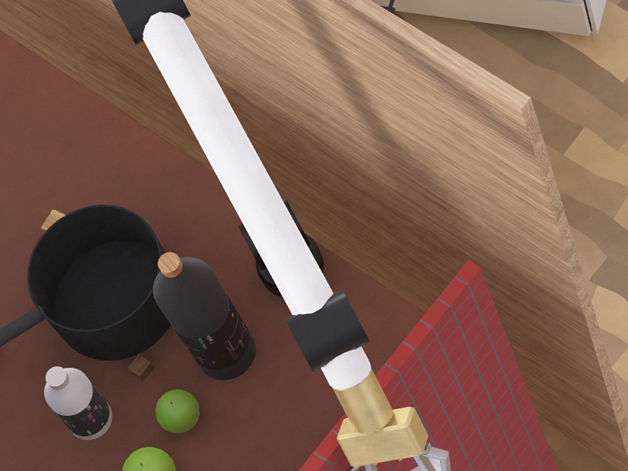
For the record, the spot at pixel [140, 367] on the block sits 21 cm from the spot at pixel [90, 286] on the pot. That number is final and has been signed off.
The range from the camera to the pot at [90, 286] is 465 cm.
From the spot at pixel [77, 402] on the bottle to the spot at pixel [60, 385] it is 6 cm.
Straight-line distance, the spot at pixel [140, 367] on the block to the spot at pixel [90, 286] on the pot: 21 cm.
